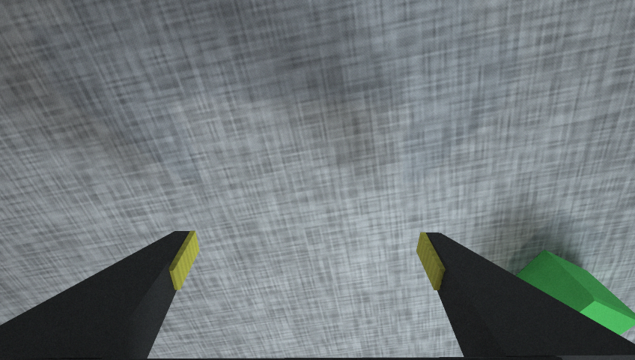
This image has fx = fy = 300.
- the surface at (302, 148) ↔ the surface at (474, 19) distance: 6.8 centimeters
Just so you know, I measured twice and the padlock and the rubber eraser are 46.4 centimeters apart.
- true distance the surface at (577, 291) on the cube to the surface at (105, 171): 18.5 centimeters
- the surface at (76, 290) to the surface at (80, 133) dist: 6 centimeters
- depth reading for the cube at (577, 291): 11.5 centimeters
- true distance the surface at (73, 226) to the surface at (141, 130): 5.6 centimeters
